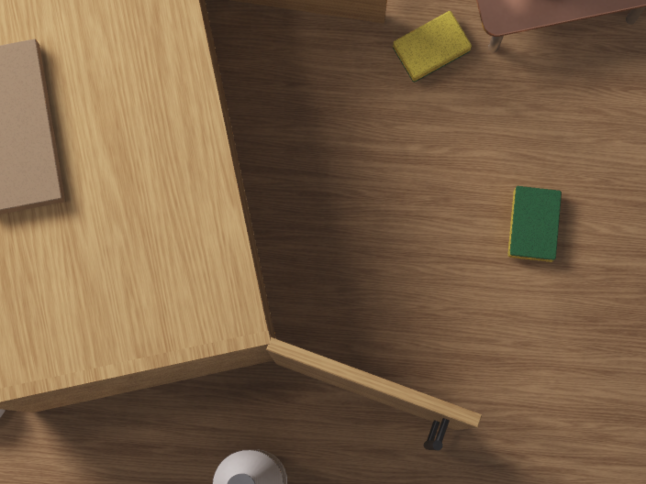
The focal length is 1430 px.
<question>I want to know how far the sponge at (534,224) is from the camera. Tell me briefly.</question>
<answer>About 179 centimeters from the camera.</answer>
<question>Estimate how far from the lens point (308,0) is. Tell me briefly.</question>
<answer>180 centimeters from the camera.</answer>
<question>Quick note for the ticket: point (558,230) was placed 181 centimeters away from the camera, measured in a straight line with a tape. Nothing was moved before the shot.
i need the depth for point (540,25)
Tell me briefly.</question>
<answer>It's 174 centimeters away.</answer>
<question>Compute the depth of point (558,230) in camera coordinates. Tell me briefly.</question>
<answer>181 centimeters, going by the figure you gave.</answer>
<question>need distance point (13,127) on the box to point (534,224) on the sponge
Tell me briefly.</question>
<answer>66 centimeters</answer>
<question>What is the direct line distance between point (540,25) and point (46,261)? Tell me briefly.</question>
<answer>It comes to 67 centimeters.</answer>
